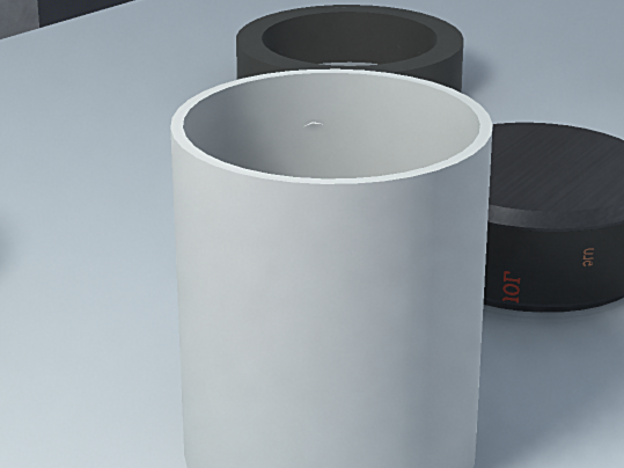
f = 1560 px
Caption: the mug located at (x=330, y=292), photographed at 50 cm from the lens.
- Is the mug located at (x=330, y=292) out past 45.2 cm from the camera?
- Yes
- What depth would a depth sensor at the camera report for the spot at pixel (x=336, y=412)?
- 51.9 cm
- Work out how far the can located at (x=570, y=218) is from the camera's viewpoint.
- 66.5 cm
